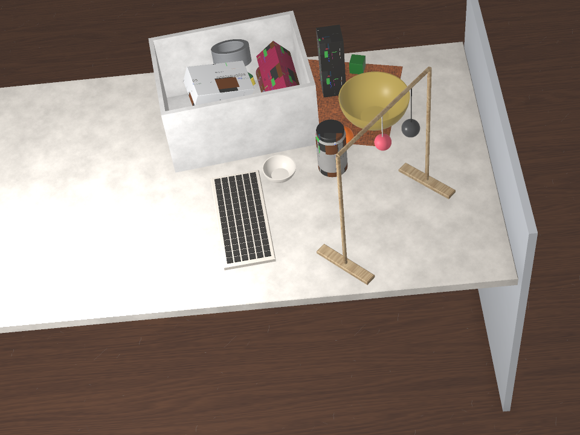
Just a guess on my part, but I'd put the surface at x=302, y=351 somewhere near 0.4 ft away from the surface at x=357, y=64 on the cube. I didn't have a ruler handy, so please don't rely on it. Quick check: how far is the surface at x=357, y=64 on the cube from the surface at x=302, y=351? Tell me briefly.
Roughly 2.9 ft.
